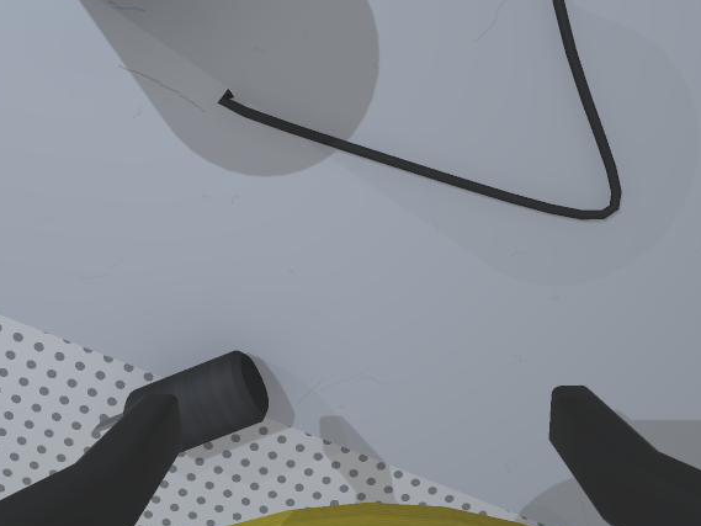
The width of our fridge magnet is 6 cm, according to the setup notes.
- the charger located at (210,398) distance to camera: 18 cm
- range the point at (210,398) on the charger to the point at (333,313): 5 cm
